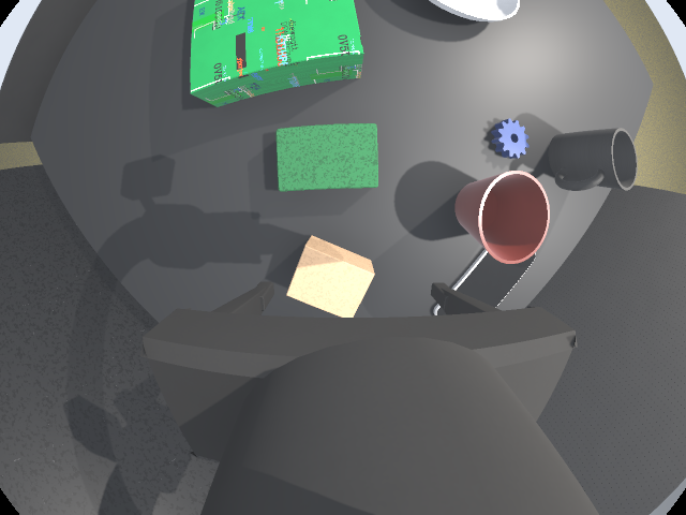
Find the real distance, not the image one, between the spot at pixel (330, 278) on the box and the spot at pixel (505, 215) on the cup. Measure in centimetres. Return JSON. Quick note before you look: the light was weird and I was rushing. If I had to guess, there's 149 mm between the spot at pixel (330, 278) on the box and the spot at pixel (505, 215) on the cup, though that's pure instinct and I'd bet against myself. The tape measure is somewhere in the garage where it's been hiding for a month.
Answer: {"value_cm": 20.3}
